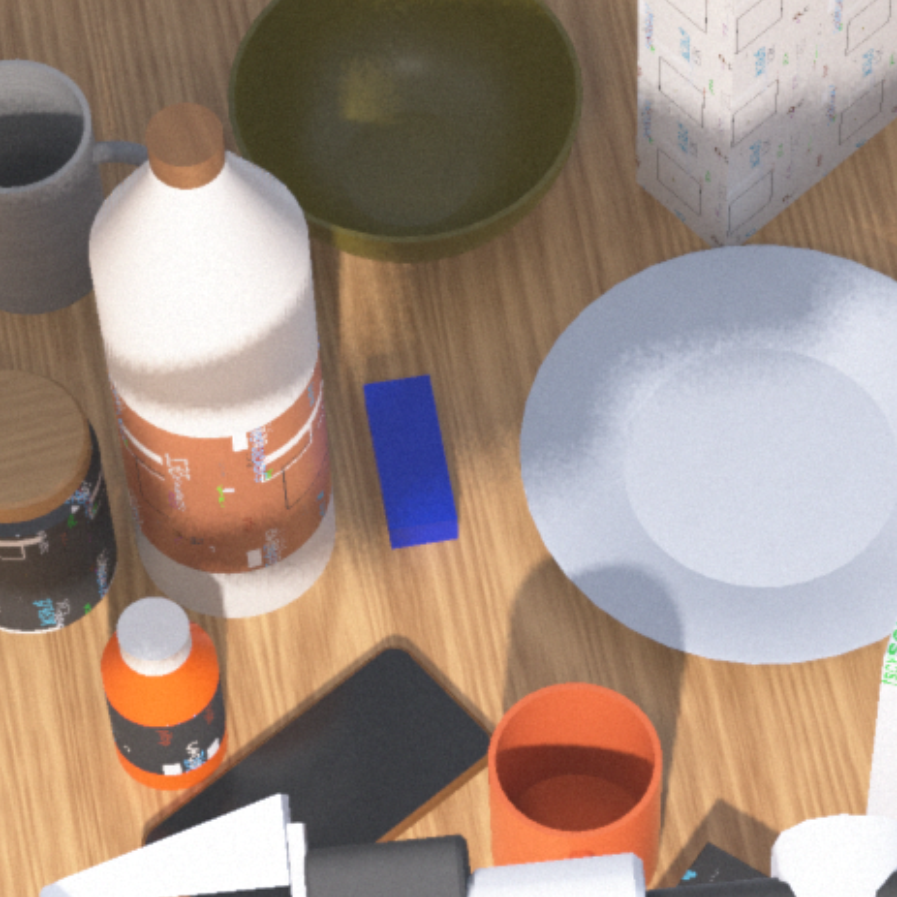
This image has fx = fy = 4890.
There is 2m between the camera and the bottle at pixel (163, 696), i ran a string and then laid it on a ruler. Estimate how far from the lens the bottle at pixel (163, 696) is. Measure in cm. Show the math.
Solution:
Distance ~ 200.0 cm (from the question)
There's nothing to calculate: the depth is 200.0 cm.
